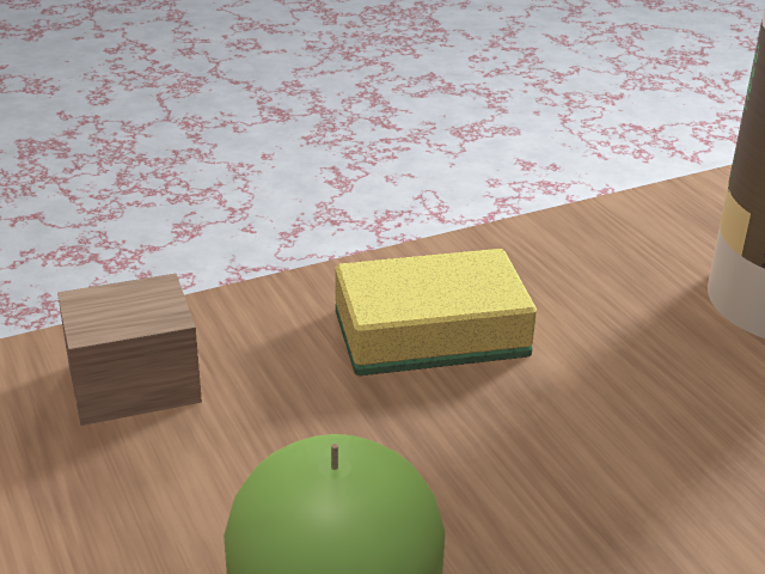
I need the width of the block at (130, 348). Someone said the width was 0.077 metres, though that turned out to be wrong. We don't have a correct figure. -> 0.057 metres.
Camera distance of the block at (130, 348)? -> 0.54 metres.
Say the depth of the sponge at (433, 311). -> 0.584 metres.
